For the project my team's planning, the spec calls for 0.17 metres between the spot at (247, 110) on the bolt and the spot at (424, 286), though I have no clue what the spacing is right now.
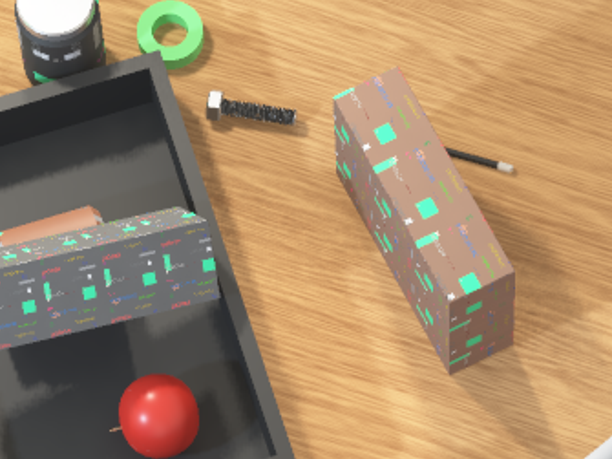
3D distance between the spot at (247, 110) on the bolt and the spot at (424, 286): 0.27 metres
